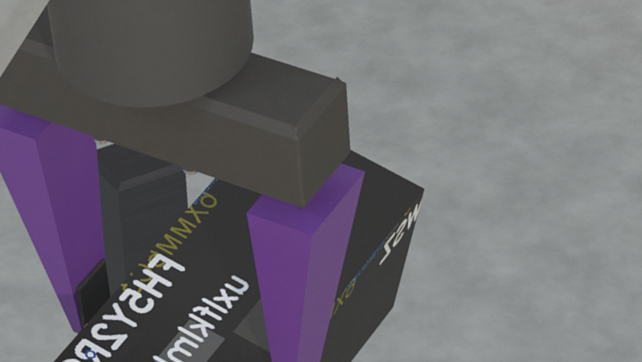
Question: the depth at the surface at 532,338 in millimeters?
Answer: About 2825mm

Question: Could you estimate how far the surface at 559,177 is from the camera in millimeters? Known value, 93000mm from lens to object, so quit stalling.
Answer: 93000mm can't be right. It looks like about 3088mm.

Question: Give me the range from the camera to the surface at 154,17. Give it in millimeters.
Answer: About 789mm

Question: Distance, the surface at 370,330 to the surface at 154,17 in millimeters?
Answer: About 241mm

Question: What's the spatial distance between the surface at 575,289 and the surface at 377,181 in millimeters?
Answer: About 1955mm

